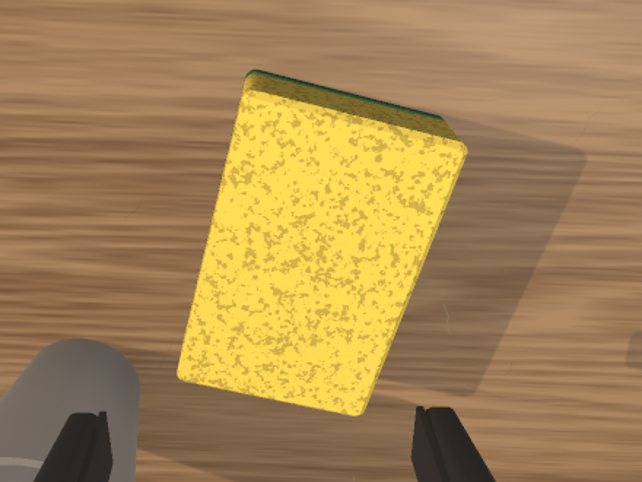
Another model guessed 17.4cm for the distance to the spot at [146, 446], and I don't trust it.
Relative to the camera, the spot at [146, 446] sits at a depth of 29.9cm.
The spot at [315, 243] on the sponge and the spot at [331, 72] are 5.9cm apart.
